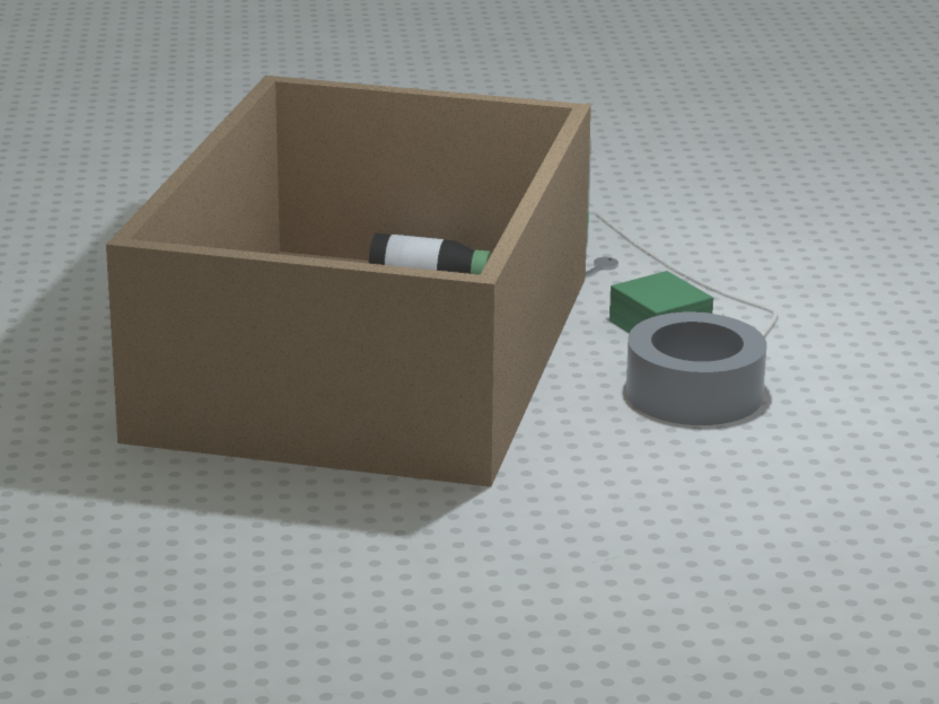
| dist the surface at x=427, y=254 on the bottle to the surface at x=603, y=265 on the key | 0.18 meters |
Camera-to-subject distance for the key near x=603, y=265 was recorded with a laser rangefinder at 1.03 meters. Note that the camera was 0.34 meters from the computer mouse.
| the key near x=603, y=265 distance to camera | 1.03 meters |
